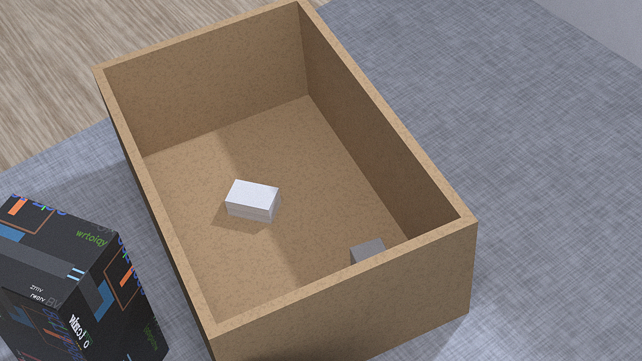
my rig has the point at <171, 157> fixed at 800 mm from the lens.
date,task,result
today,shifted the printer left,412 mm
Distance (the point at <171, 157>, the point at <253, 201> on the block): 117 mm.
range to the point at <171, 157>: 800 mm.
